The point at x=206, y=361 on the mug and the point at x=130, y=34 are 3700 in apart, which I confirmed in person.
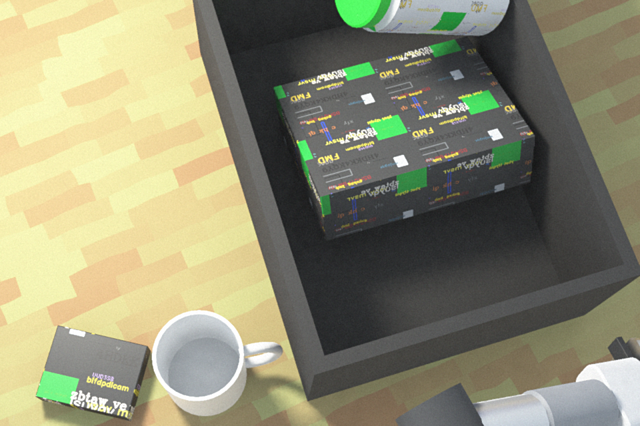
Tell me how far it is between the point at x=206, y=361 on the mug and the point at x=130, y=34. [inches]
I think there's been a mix-up: it looks like 14.9 in, not 3700 in.

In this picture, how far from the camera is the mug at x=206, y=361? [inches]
~38.9 in

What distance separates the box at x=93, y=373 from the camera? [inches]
~37.5 in

